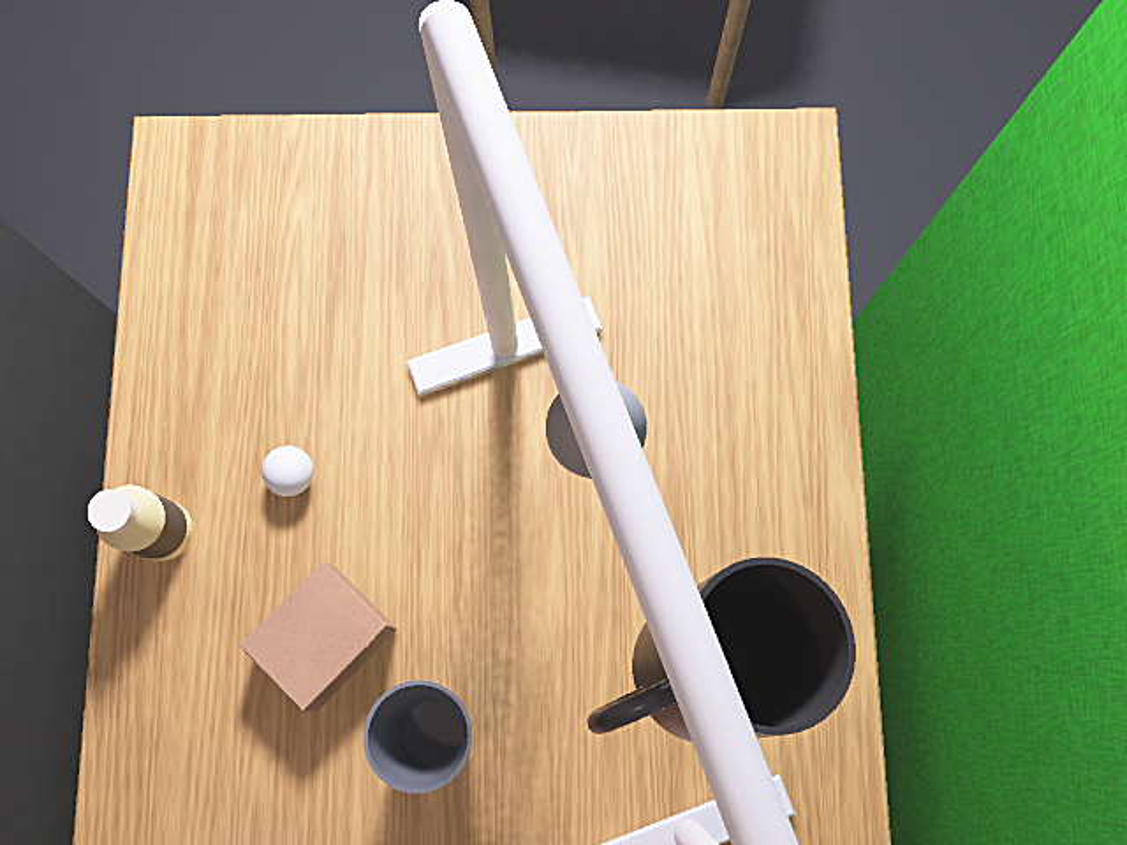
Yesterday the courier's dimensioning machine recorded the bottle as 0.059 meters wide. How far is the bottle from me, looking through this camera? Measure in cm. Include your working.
True span ≈ 5.9 cm (from the question)
Edge pixels: (130, 551), (150, 491)
Span in pixels = sqrt((150 - 130)^2 + (551 - 491)^2) = 63 px
Focal length ≈ 1120 px
Depth = focal length * true span / span in pixels = 1120 * 5.9 / 63 = 104.9 cm
